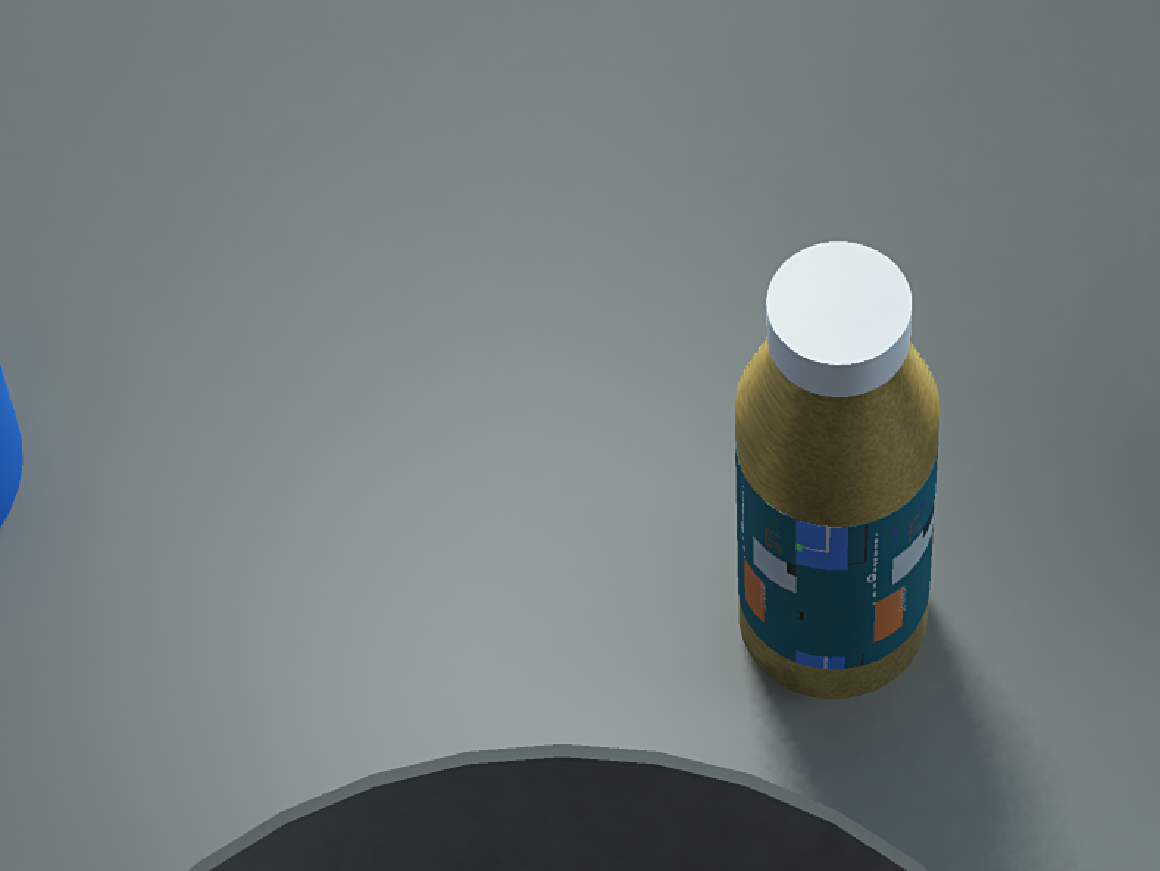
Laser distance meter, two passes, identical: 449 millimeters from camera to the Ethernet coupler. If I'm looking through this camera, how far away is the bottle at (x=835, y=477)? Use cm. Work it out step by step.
True size ≈ 4.3 cm
Edge pixels: (735, 470), (935, 470)
Size in pixels = 935 - 735 = 200 px
Focal length ≈ 4190 px
Depth = focal length × true size / size in pixels = 4190 × 4.3 / 200 = 90.1 cm
